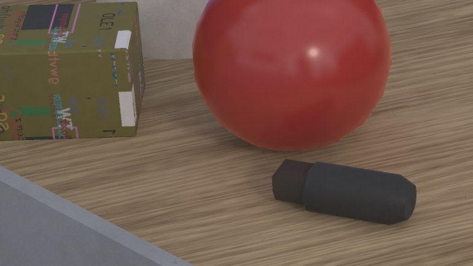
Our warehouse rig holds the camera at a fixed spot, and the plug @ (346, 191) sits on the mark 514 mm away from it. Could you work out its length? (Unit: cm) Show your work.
Depth: about 51.4 cm (given)
Endpoints: (272, 179), (415, 203)
Span in the image = sqrt((415 - 272)^2 + (203 - 179)^2) = 145 px
Focal length: about 1730 px
Real span = depth * span in the image / focal length = 51.4 * 145 / 1730 = 4.3 cm
